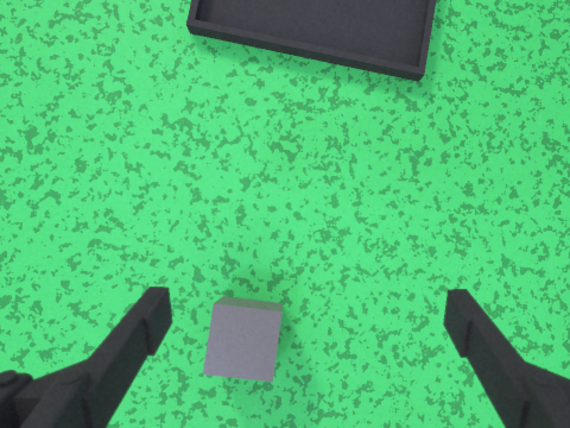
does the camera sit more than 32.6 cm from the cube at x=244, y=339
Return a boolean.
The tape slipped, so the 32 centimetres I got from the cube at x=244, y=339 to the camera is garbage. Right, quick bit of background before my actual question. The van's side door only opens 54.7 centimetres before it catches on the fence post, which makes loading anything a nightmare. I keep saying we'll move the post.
False.
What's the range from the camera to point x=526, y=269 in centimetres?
29 cm.
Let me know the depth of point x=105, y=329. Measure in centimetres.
28.6 cm.
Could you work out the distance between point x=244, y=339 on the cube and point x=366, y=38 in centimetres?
22.5 cm.
